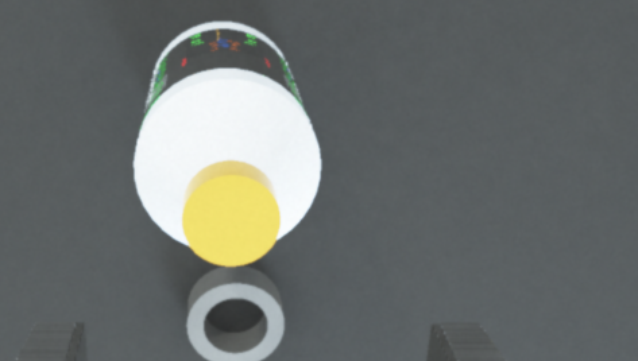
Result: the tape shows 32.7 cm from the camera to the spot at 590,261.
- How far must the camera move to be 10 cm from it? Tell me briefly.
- Going by the figure you gave, it's 22.7 cm.
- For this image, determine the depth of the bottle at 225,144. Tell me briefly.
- The camera is 19.4 cm from the bottle at 225,144.
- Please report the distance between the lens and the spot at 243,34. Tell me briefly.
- That's 26 cm.
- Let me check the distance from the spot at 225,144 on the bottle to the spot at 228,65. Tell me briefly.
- Straight line: 3.3 cm.
